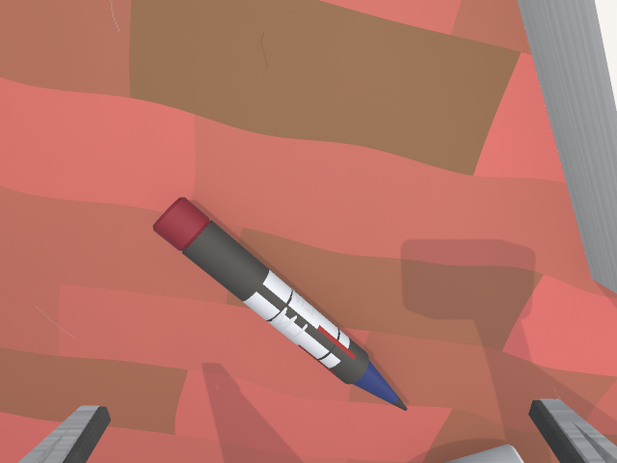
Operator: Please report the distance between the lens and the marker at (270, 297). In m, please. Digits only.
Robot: 0.117
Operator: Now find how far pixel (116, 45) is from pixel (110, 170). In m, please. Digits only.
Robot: 0.038
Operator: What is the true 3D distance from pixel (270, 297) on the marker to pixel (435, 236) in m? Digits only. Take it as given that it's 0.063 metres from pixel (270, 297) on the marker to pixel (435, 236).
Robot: 0.063
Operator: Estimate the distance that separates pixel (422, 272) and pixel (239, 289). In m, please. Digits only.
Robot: 0.068
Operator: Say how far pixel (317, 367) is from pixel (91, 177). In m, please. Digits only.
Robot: 0.111
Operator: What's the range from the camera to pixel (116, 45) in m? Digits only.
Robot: 0.103
